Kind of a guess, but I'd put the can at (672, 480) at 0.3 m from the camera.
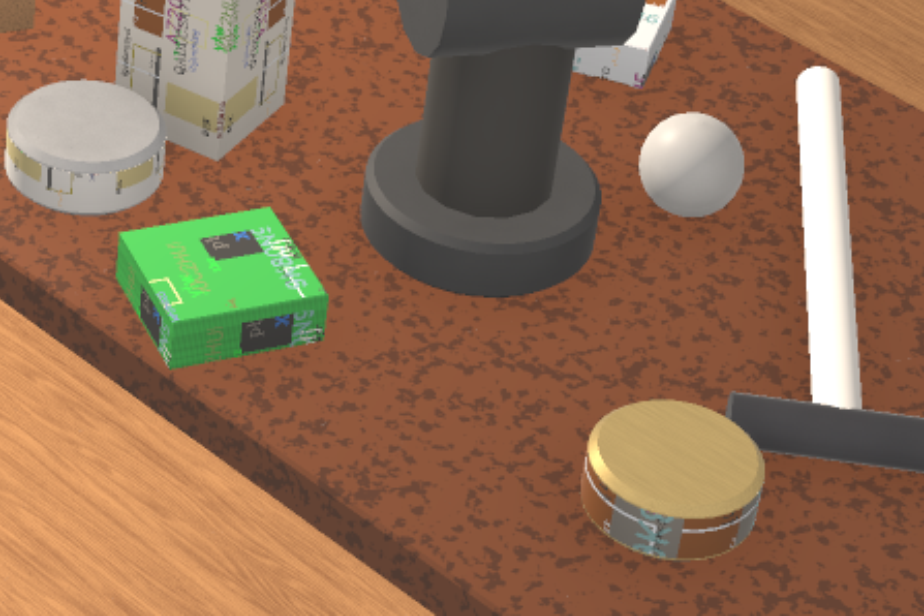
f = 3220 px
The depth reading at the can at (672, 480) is 1.5 m.
